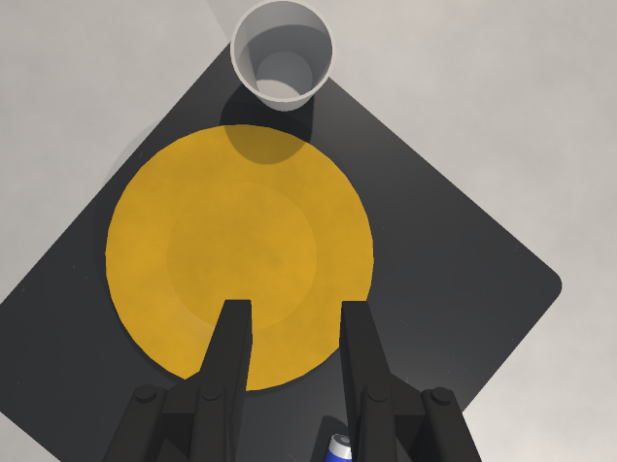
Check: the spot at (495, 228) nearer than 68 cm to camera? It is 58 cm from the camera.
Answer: yes
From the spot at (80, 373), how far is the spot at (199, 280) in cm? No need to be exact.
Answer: 17 cm
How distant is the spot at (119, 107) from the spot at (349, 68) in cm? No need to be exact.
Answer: 27 cm
